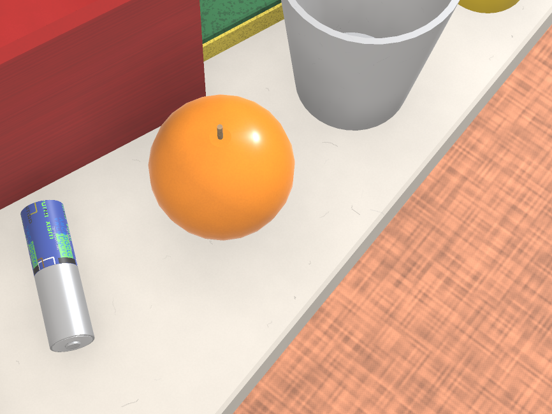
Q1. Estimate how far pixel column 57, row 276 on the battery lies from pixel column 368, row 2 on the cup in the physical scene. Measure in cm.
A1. About 20.8 cm

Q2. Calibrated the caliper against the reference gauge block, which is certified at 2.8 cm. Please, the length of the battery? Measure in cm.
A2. About 7.3 cm

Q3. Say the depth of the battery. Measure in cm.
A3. About 53.4 cm

